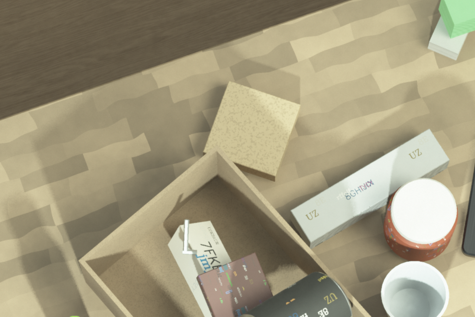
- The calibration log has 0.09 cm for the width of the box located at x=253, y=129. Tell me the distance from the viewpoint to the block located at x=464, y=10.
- 2.6 m
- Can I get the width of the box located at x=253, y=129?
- It looks closer to 0.09 m, so I'd double-check that 0.09 cm.
